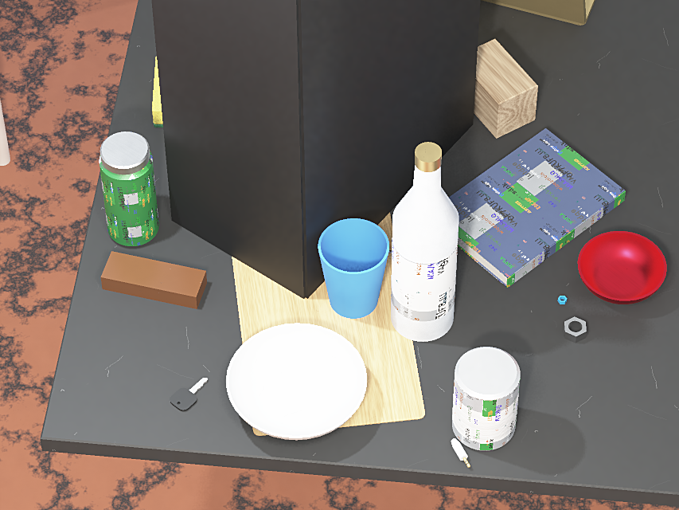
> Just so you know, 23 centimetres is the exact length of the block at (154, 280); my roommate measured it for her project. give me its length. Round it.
23 centimetres
